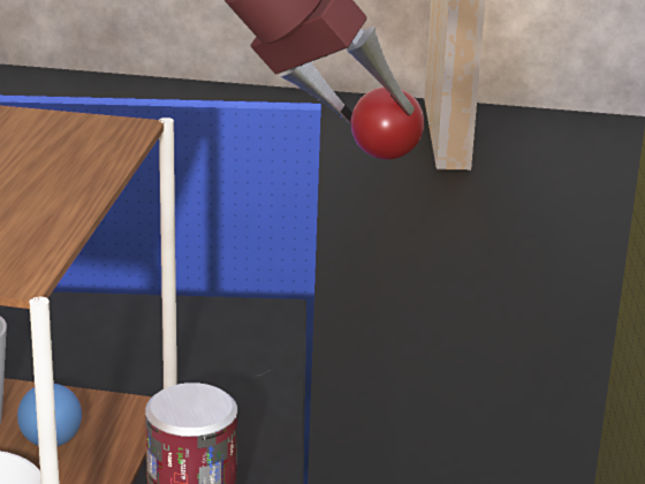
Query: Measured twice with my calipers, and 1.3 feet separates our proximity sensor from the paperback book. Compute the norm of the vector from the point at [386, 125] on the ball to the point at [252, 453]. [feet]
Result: 1 foot
